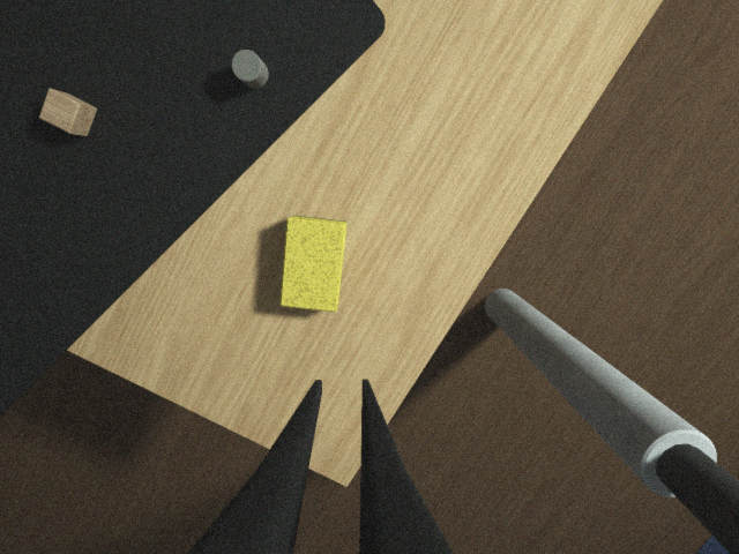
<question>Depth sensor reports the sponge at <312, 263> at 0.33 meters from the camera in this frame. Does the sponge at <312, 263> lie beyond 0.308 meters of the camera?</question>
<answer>Yes</answer>
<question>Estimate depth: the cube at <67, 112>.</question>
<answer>0.307 meters.</answer>
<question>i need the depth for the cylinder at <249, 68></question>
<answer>The camera is 0.3 meters from the cylinder at <249, 68>.</answer>
